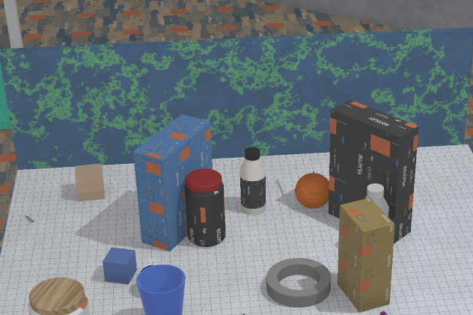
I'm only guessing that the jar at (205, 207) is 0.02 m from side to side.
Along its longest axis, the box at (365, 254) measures 0.19 m.
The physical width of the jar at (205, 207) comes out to 0.07 m.
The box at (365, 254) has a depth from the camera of 1.73 m.
